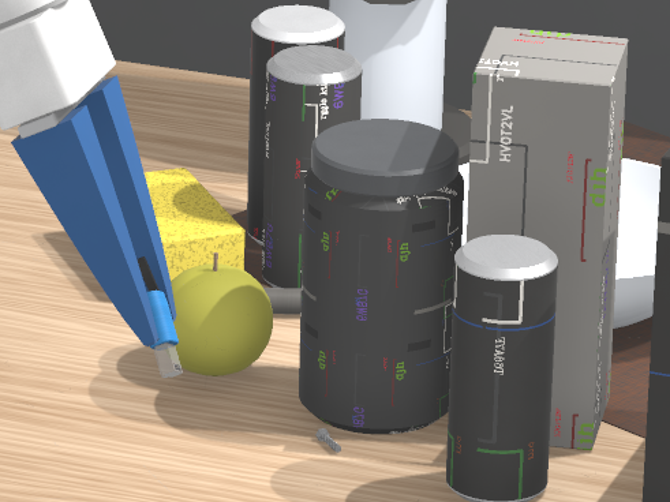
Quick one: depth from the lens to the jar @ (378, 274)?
roughly 9.2 feet

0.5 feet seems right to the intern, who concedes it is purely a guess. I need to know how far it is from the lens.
roughly 9.2 feet

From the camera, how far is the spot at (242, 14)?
roughly 11.9 feet

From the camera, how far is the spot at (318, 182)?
roughly 9.3 feet

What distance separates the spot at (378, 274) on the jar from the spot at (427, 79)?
roughly 1.1 feet

